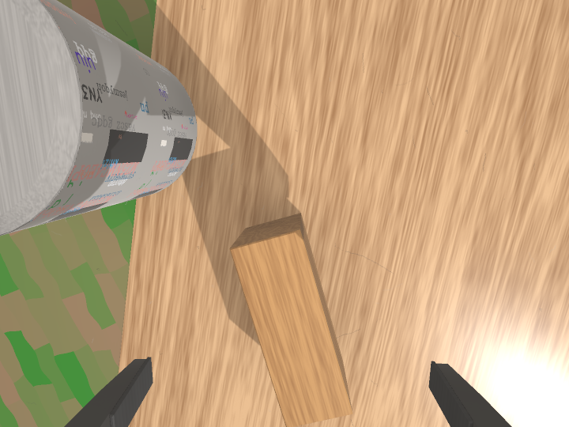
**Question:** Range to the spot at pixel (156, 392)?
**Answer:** Approximately 22.4 cm.

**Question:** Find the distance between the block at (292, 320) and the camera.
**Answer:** Roughly 16.3 cm.

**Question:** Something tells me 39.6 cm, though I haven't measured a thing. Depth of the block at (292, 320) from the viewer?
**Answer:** Its depth is about 16.3 cm.

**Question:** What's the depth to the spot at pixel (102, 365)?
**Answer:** Estimated at 22.3 cm.

